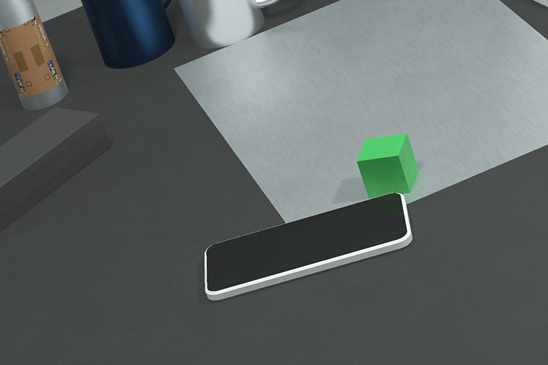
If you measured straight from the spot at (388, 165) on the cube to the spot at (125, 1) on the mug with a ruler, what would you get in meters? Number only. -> 0.44
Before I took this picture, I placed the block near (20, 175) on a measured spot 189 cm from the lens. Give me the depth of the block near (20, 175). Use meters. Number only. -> 1.89
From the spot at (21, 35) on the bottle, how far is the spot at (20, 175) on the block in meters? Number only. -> 0.2
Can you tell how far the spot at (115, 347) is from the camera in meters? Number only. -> 1.66
